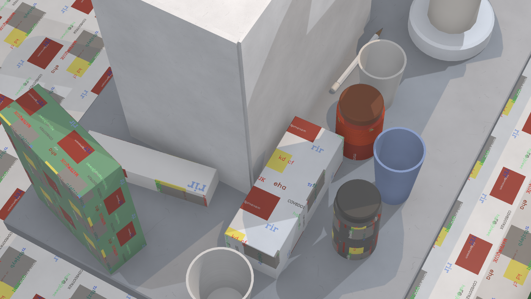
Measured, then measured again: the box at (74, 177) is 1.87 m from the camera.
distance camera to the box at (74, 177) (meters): 1.87
